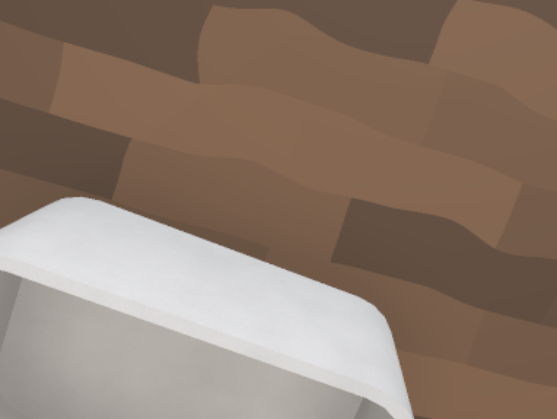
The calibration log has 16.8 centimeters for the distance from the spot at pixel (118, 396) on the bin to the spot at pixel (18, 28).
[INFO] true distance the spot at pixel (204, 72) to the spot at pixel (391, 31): 8 centimeters
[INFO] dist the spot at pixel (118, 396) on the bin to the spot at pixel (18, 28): 16.8 centimeters
